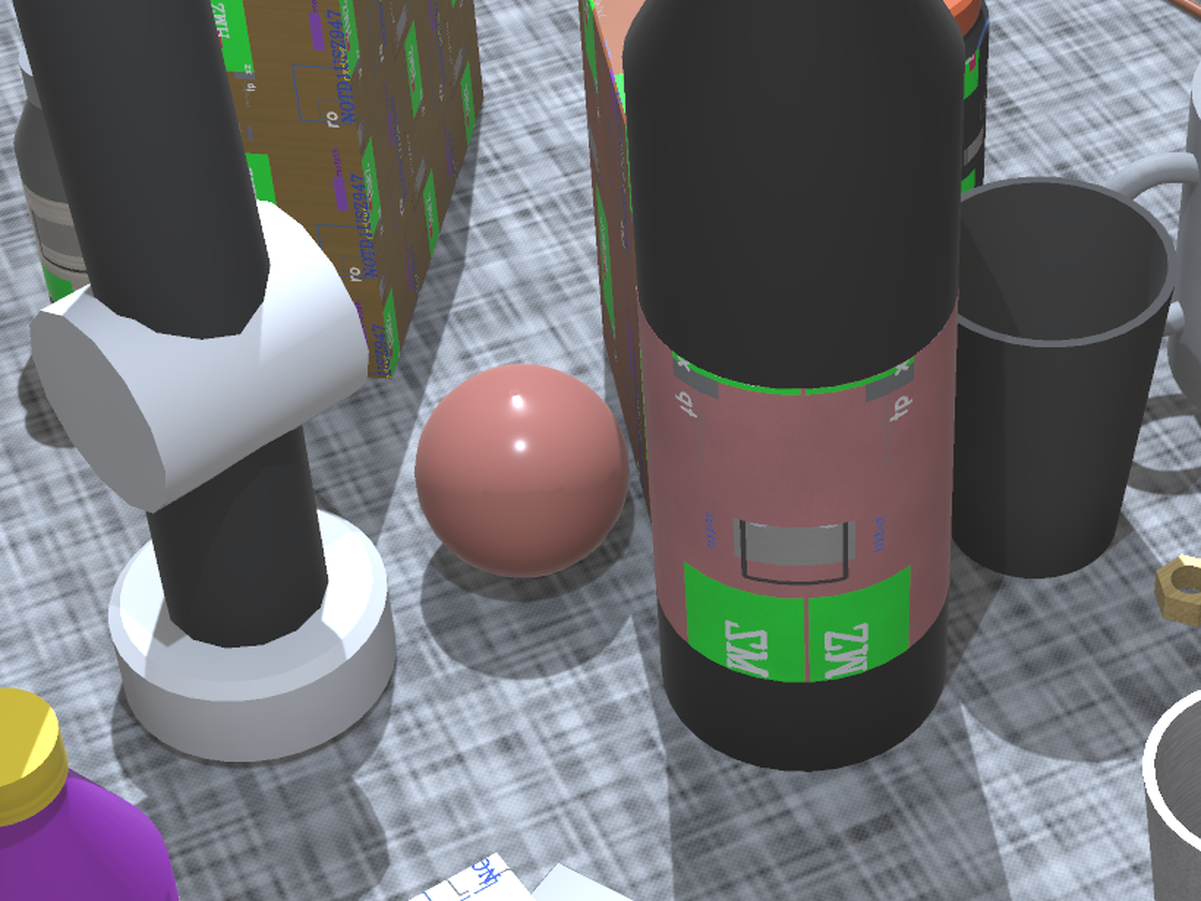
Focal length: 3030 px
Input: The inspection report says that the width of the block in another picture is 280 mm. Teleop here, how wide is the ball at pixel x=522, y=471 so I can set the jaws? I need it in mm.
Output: ~65 mm.
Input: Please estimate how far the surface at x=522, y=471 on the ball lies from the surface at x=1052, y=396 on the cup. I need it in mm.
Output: ~162 mm.
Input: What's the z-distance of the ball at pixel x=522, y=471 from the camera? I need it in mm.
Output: ~914 mm.
